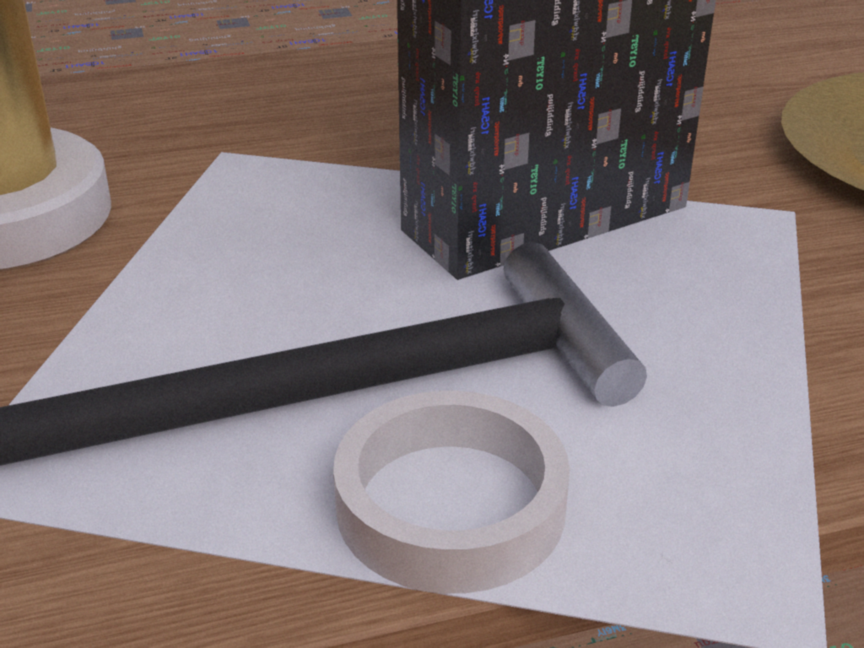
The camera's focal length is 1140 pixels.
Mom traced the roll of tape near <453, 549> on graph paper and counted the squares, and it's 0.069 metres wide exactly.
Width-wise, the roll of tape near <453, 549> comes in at 0.069 metres.
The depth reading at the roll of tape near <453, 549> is 0.321 metres.
